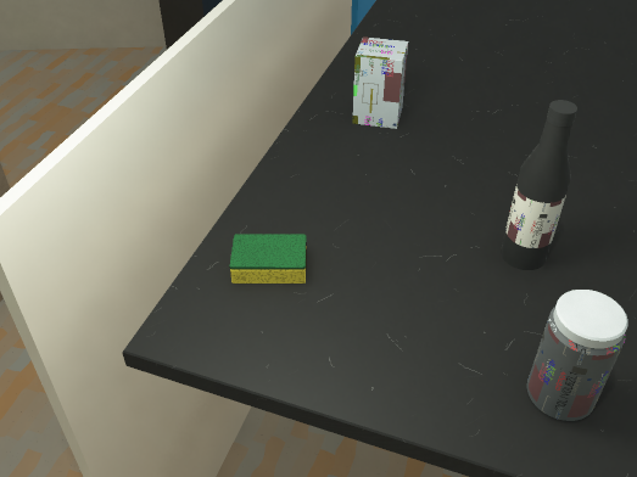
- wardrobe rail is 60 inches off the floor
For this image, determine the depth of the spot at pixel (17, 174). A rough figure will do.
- 100 inches
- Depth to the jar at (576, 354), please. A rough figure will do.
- 26 inches
